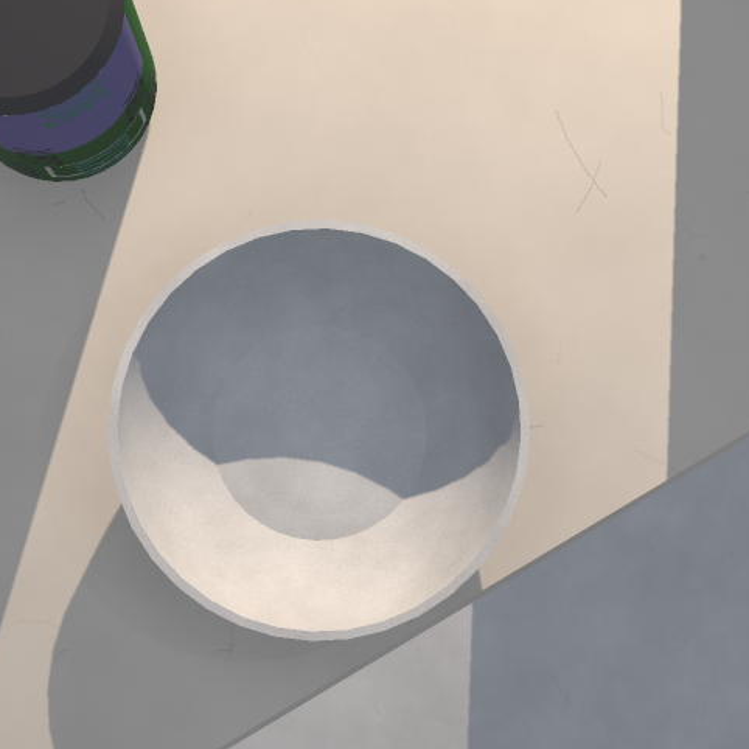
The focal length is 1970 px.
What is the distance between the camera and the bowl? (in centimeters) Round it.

~67 cm.

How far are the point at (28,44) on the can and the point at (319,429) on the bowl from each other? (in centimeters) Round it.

~18 cm.

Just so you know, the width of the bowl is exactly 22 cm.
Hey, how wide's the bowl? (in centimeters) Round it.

22 cm.

